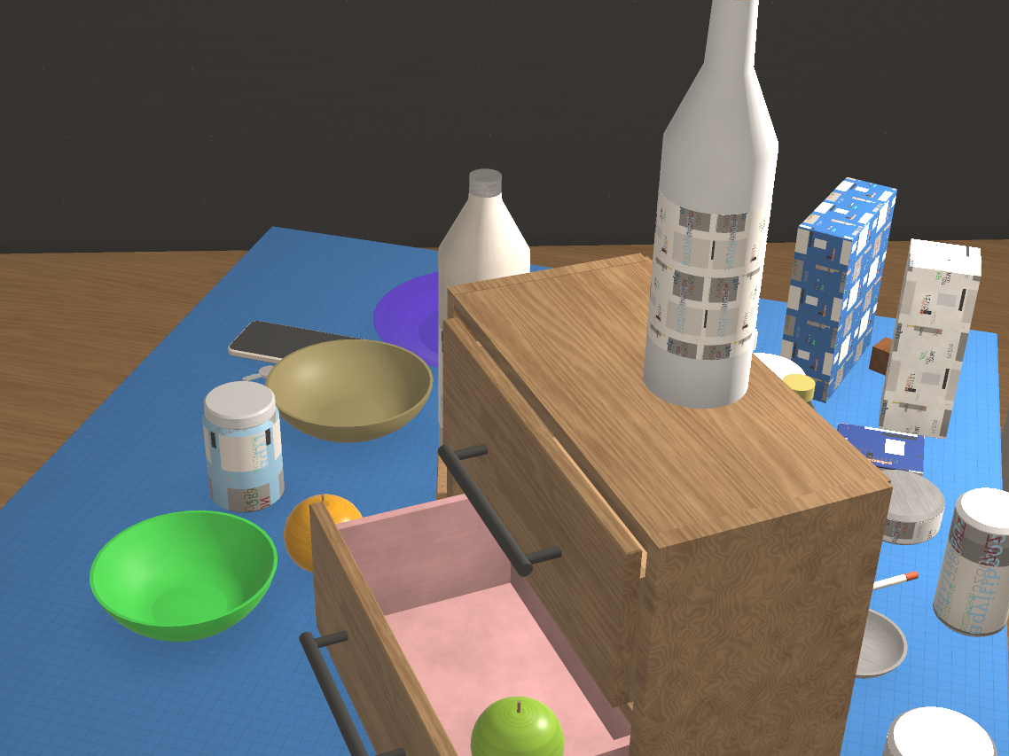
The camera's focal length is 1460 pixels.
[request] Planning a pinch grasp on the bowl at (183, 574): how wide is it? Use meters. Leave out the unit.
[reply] 0.15
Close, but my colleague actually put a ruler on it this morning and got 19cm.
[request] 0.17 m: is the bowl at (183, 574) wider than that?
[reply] yes
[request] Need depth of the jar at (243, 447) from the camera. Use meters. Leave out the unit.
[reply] 1.68
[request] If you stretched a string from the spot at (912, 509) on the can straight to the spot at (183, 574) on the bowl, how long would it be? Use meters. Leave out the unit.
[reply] 0.84
